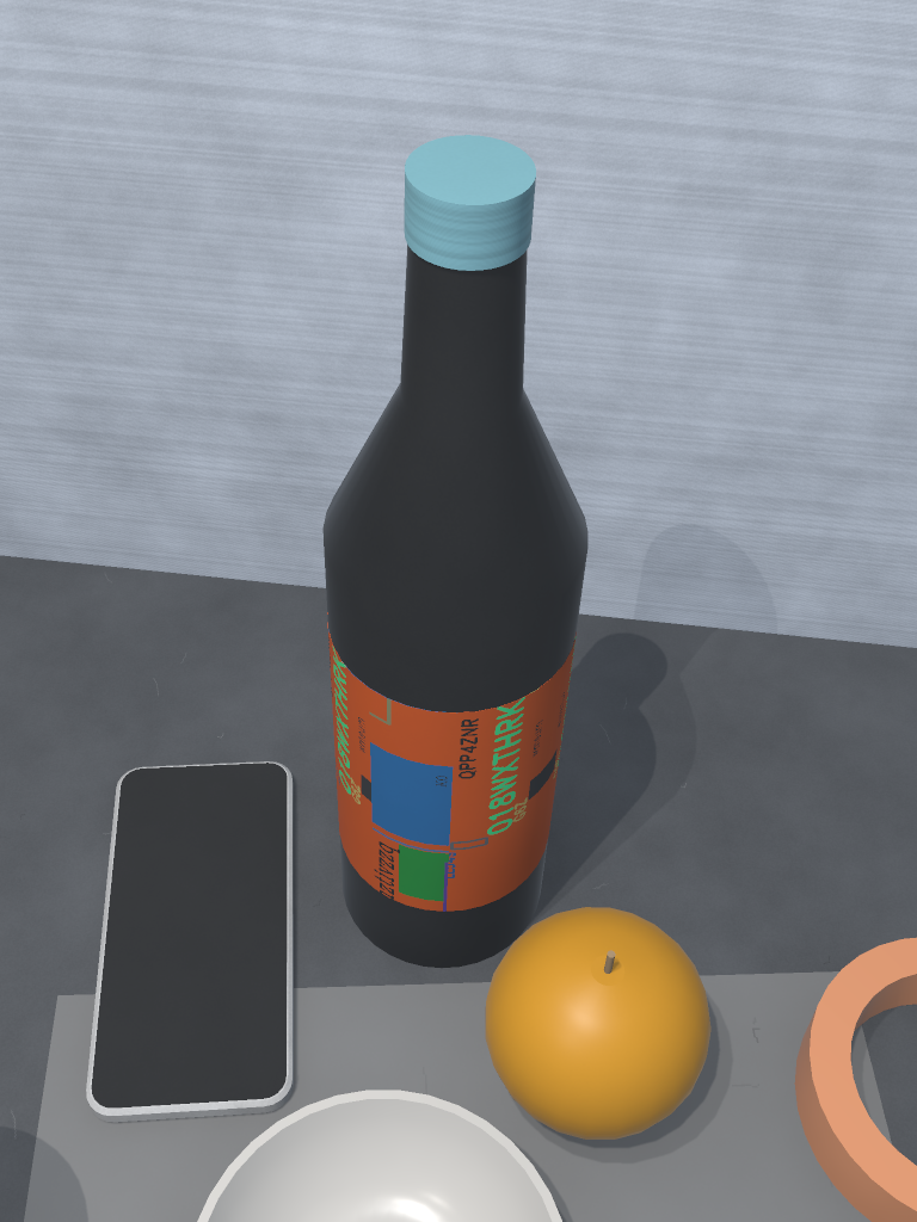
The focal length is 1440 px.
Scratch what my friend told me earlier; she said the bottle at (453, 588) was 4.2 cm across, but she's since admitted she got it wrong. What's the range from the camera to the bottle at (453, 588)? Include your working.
Physical size ≈ 7.4 cm
Edges: (324, 551), (586, 551)
Size in the image = 586 - 324 = 262 px
Depth = focal length × physical size / size in the image = 1440 × 7.4 / 262 = 40.7 cm
